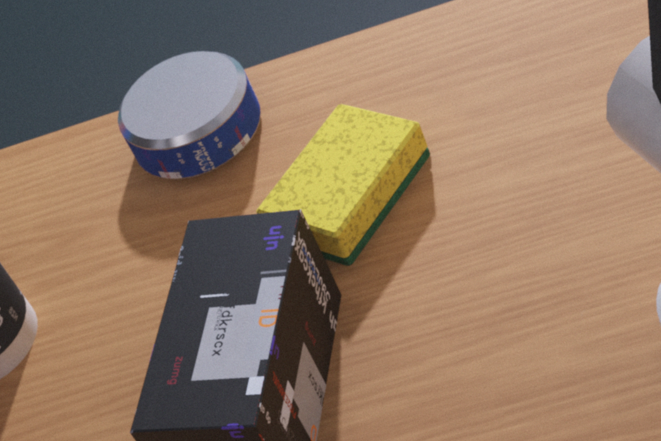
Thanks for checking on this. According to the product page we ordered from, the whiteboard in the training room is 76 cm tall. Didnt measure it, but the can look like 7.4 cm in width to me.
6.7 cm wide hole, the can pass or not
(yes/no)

No

